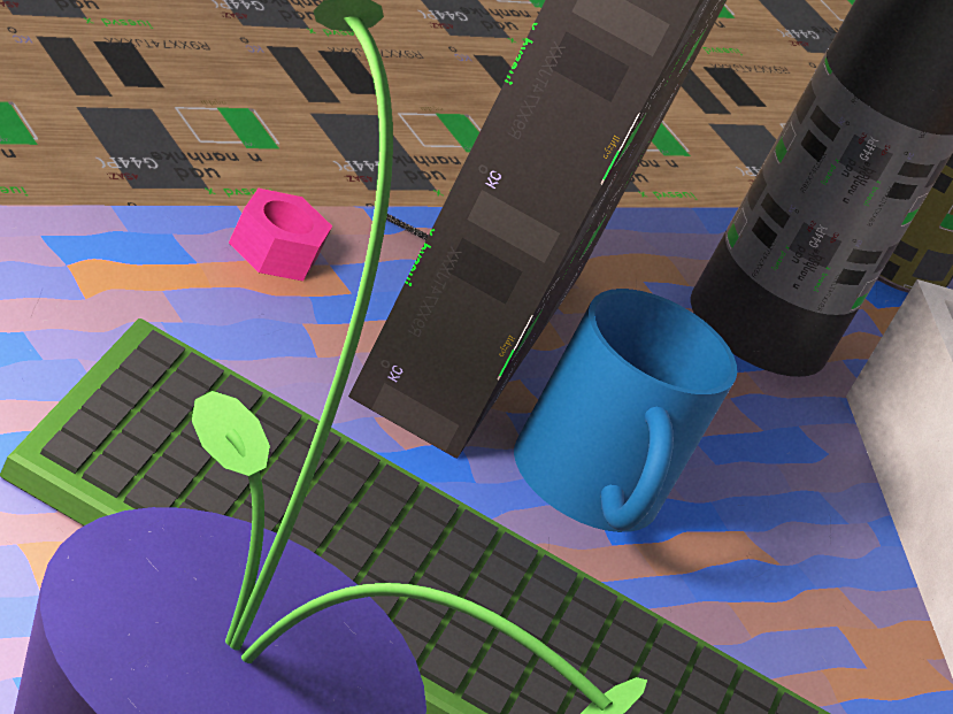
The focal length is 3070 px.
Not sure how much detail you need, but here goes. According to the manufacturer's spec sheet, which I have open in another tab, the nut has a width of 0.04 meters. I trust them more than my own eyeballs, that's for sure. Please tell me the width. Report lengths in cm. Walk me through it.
Real size ≈ 4.0 cm, as given
No estimate is needed, so the answer is 4.0 cm.
